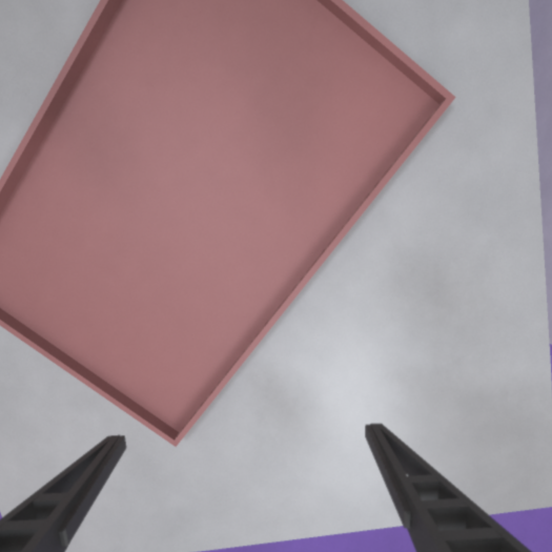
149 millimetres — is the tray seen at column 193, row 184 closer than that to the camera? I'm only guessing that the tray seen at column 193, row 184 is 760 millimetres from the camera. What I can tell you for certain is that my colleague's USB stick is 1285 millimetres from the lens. No
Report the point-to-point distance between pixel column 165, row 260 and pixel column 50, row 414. The 3D distance between pixel column 165, row 260 and pixel column 50, row 414 comes to 146 millimetres.
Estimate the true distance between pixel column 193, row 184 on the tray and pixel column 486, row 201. In the real scene, pixel column 193, row 184 on the tray and pixel column 486, row 201 are separated by 177 millimetres, point to point.
